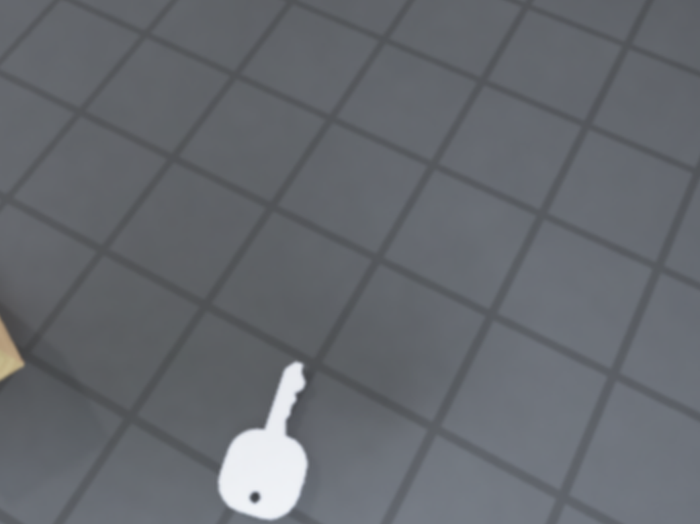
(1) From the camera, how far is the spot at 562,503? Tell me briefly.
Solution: The depth is 0.207 m.
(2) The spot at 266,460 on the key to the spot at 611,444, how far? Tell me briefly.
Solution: 0.108 m or so.
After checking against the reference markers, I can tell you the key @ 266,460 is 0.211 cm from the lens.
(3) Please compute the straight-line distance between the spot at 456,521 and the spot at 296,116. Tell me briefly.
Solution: The distance is about 0.158 m.
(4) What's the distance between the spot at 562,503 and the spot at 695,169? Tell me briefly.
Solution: roughly 0.134 m
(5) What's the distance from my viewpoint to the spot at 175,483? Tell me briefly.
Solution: It's roughly 0.212 m from the lens.
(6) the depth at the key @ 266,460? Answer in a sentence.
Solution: About 0.211 m, going by the photo. Is 0.211 cm a typo?
